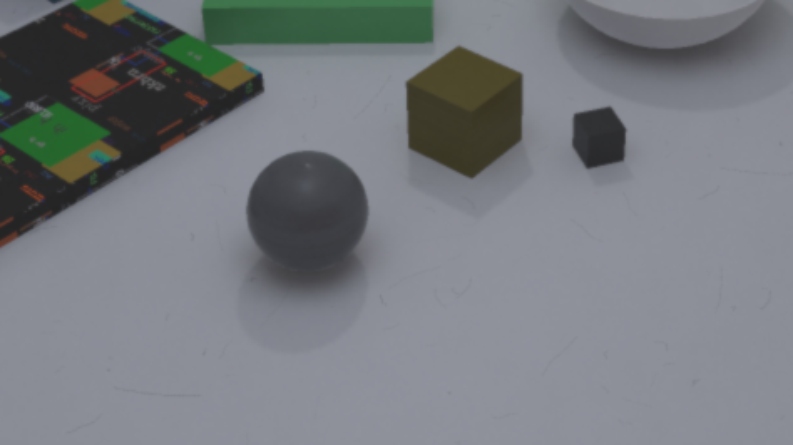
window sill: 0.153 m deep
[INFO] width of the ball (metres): 0.064
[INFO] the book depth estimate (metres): 0.929
